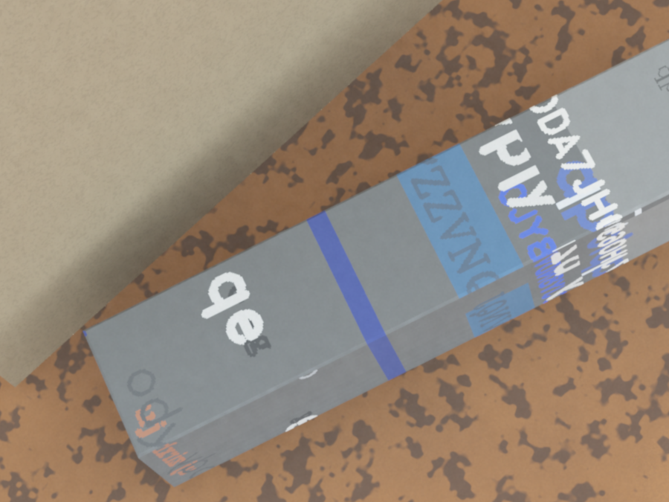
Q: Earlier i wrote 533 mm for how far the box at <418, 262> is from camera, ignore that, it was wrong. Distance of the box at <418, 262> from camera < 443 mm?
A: no
